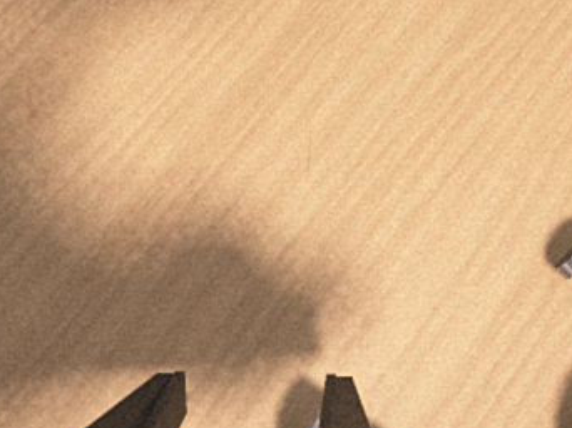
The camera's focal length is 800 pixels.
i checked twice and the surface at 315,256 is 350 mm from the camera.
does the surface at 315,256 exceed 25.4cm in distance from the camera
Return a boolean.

True

